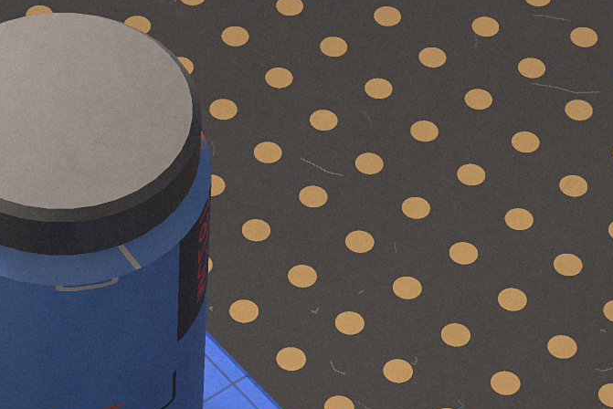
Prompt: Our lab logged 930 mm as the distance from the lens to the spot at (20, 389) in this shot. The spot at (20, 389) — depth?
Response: 930 mm.

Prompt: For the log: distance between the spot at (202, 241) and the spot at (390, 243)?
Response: About 1543 mm.

